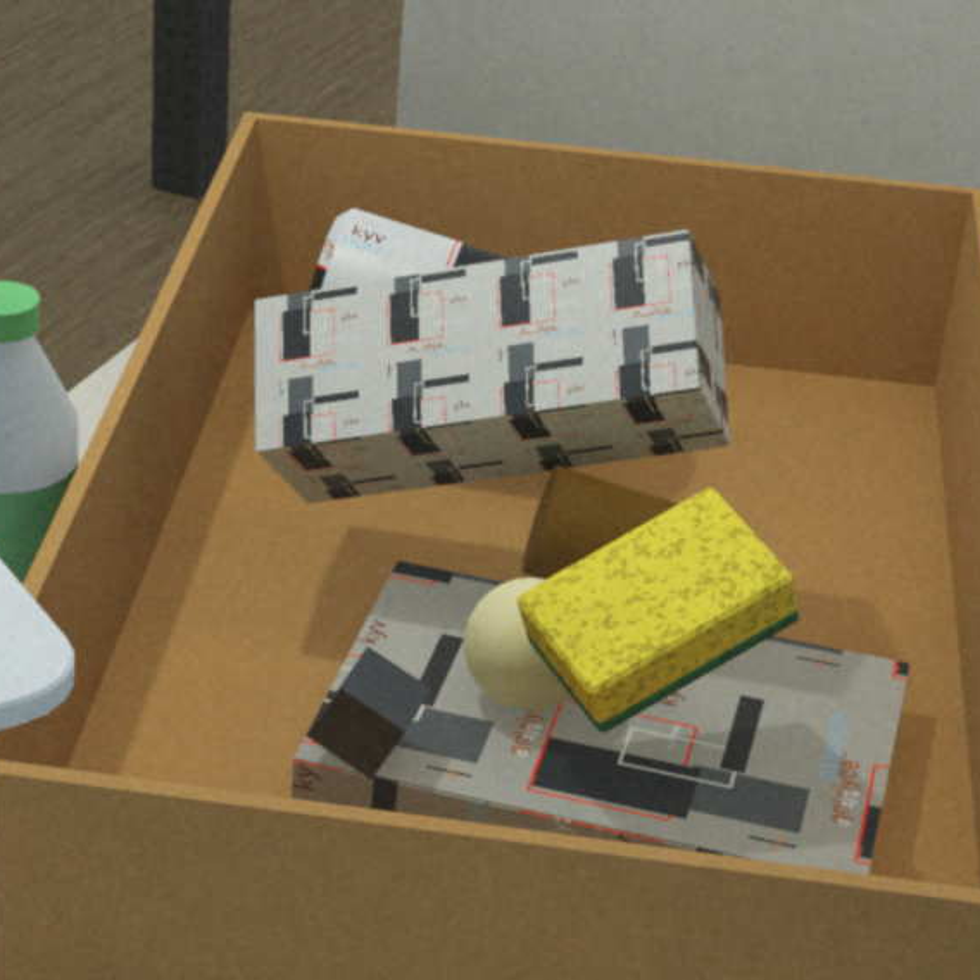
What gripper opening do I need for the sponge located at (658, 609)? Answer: 67 mm
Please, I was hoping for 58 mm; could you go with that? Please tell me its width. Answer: 67 mm
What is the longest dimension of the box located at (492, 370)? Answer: 208 mm
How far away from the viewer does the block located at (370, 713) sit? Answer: 1044 mm
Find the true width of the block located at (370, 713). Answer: 32 mm
